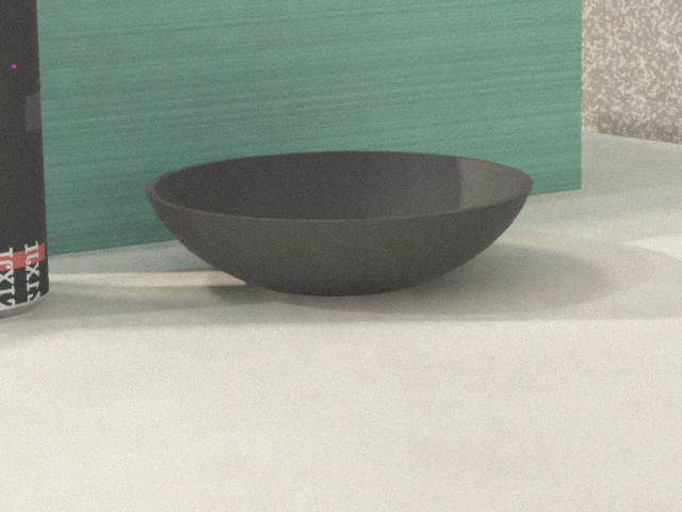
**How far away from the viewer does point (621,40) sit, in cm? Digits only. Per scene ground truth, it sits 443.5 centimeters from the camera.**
443.5

